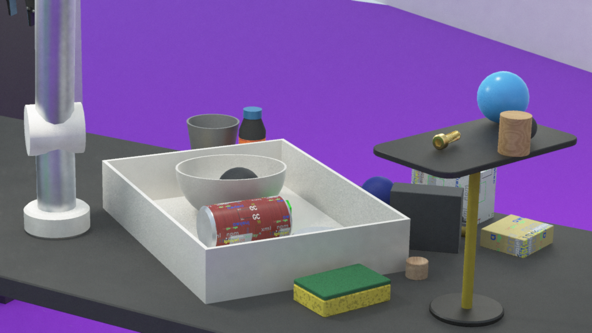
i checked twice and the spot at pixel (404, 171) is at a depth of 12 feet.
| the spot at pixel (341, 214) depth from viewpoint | 5.6 feet |
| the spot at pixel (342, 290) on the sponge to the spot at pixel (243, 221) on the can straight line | 0.6 feet |
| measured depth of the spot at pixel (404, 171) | 12 feet |
